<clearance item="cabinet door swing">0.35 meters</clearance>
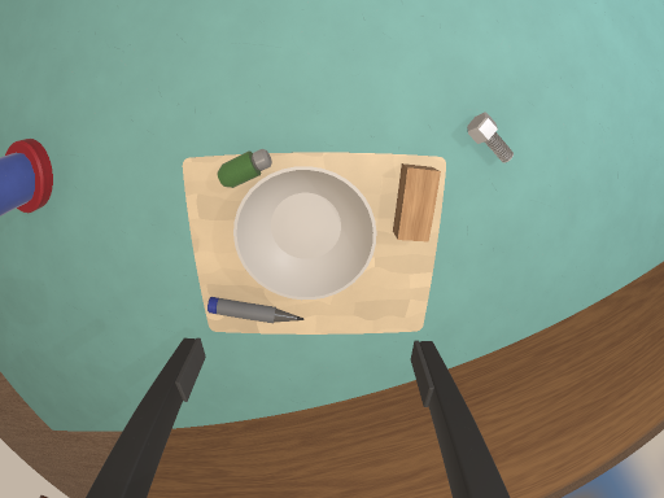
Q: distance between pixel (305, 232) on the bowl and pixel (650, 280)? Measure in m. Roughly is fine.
about 0.96 meters

